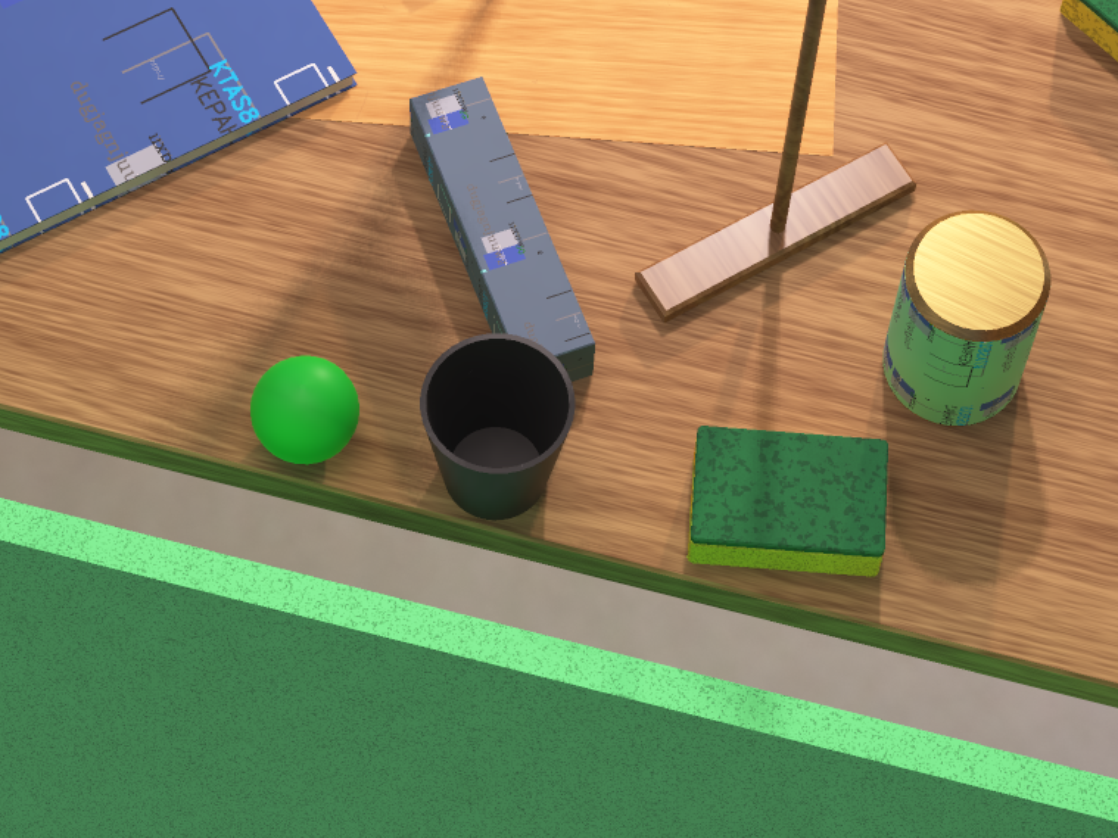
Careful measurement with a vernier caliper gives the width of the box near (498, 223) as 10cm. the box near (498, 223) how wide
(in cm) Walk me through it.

Physical size ~ 10.0 cm (from the question)
No estimate is needed, so the answer is 10.0 cm.
